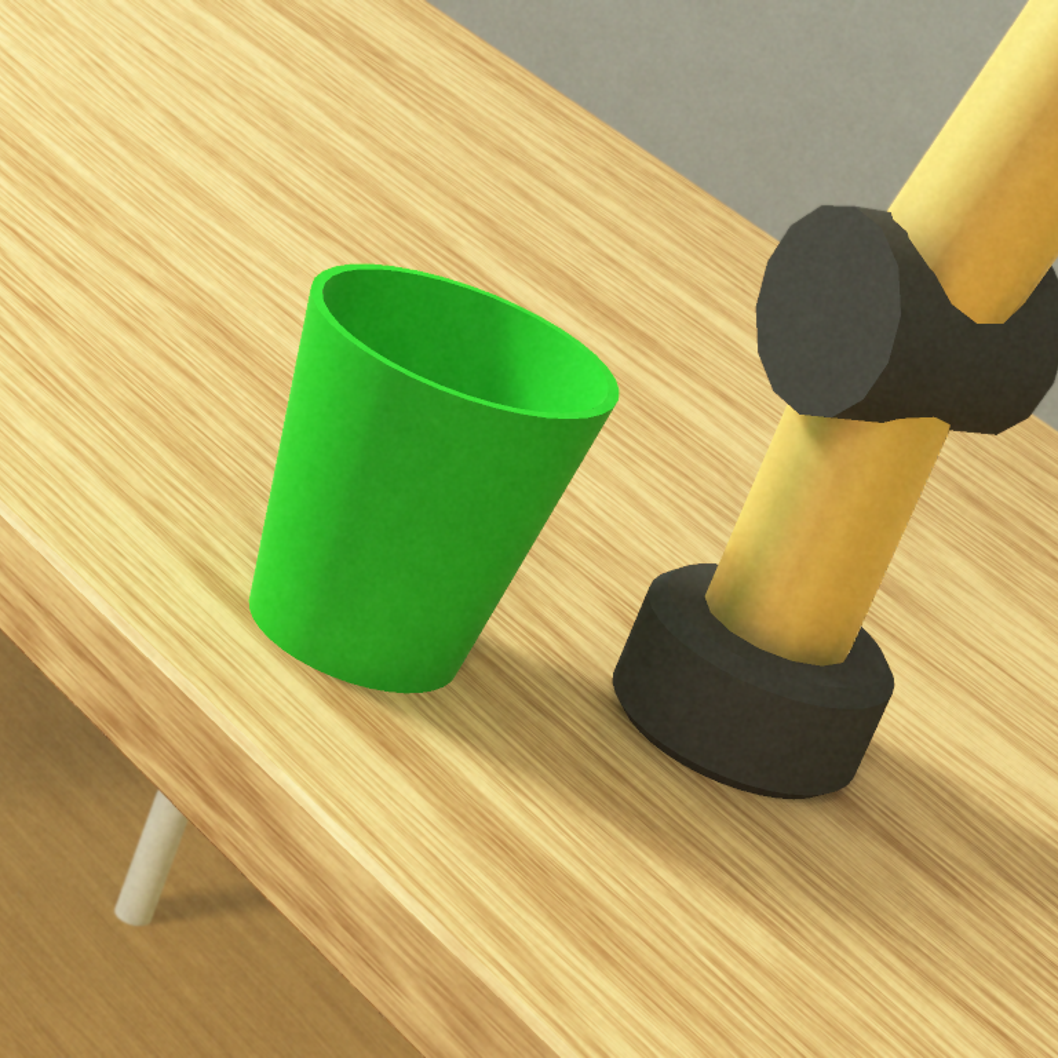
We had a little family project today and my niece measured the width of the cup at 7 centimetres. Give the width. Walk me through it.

True size ≈ 7.0 cm (your figure)
There's nothing to calculate: the width is 7.0 cm.
